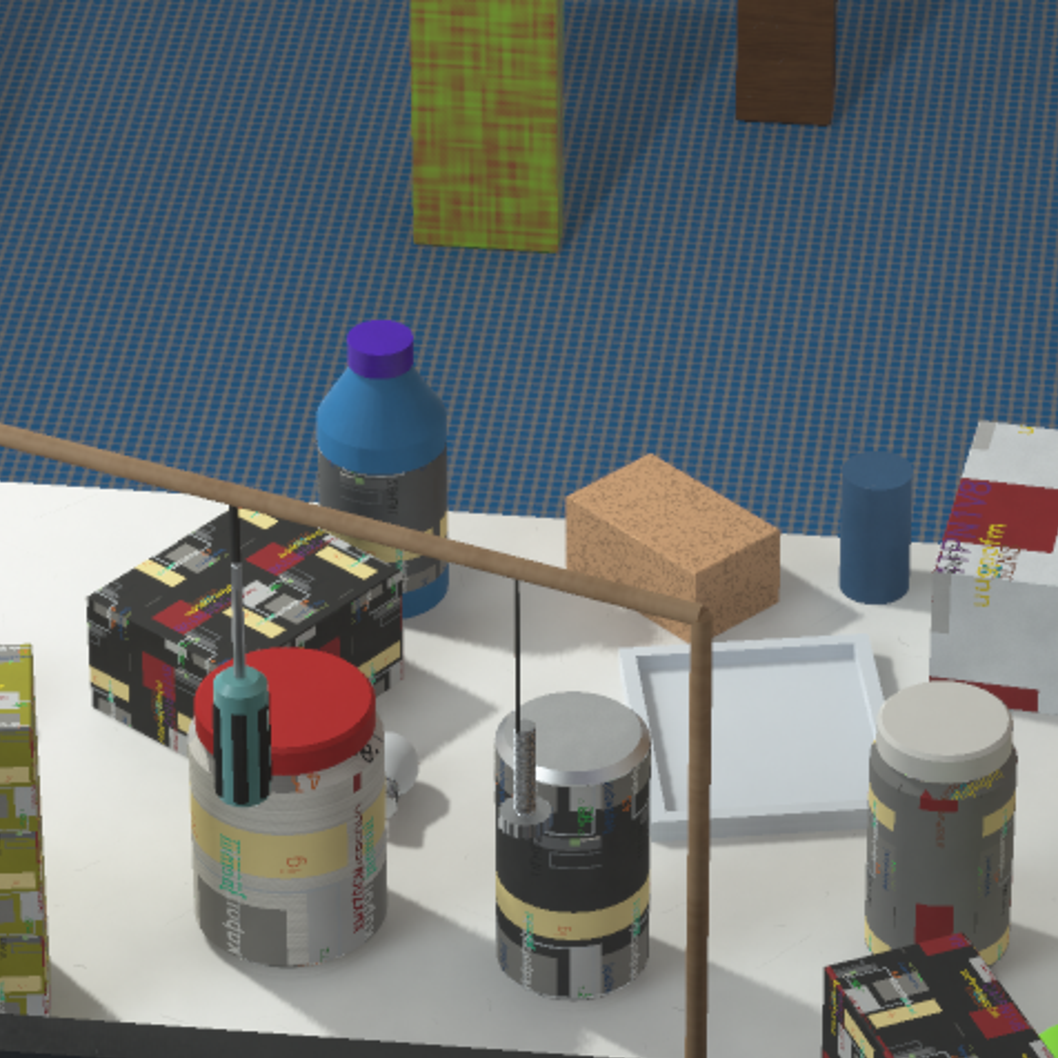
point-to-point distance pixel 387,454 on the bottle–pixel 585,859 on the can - 0.3 m
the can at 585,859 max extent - 0.13 m
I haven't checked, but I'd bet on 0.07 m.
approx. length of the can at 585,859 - 0.13 m
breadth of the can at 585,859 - 0.07 m
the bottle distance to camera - 3.13 m
